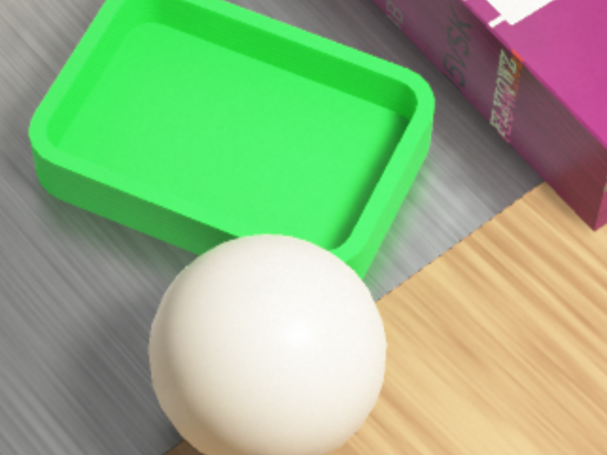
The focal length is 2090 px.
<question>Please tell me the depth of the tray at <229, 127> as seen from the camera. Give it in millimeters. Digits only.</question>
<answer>664</answer>
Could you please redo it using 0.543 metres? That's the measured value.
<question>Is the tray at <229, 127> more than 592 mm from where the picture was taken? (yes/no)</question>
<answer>no</answer>
